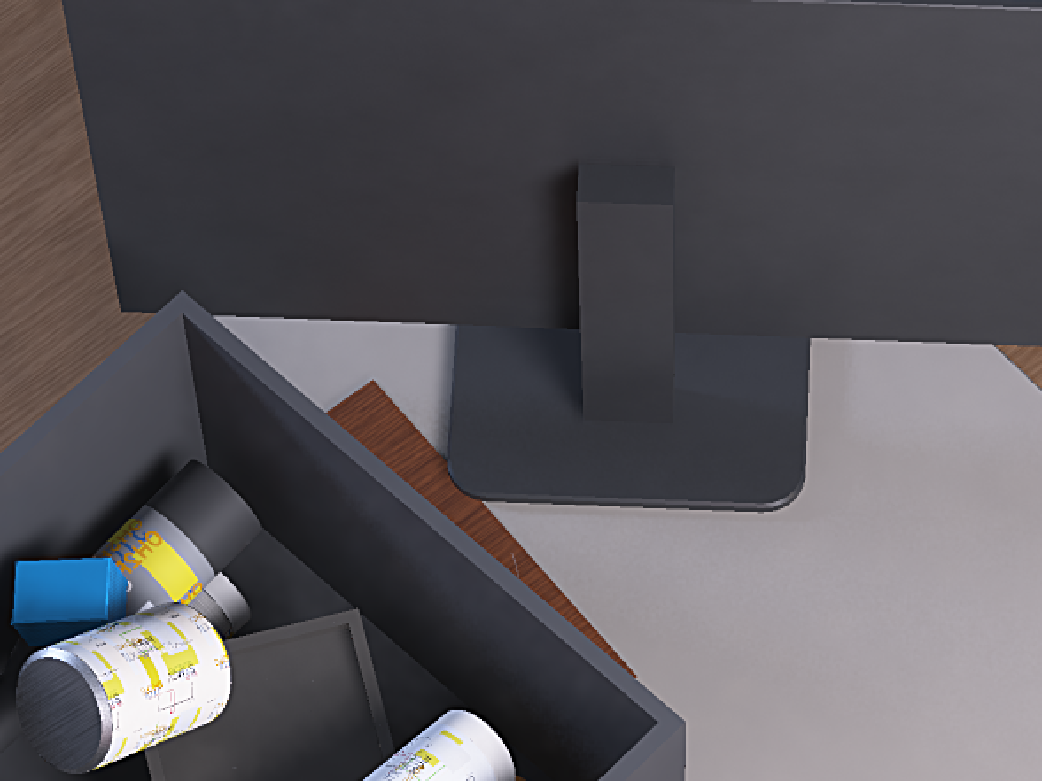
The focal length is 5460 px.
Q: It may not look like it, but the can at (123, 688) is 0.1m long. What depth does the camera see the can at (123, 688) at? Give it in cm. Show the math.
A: True size ≈ 10.0 cm (given)
Edges: (22, 727), (224, 646)
Size in the image = sqrt((224 - 22)^2 + (727 - 646)^2) = 218 px
Distance = focal length * true size / size in the image = 5460 * 10.0 / 218 = 250.5 cm
